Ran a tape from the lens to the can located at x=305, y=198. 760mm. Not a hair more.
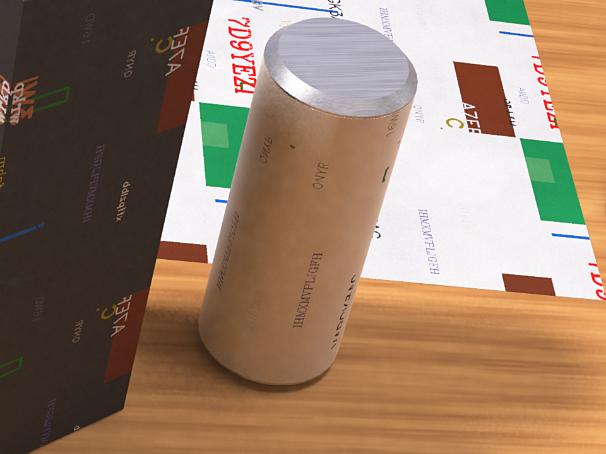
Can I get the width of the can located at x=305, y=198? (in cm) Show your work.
Distance ≈ 76.0 cm (from the question)
Edges: (232, 184), (378, 219)
Size in the image = sqrt((378 - 232)^2 + (219 - 184)^2) = 150 px
Focal length ≈ 2190 px
Real size = distance * size in the image / focal length = 76.0 * 150 / 2190 = 5.2 cm
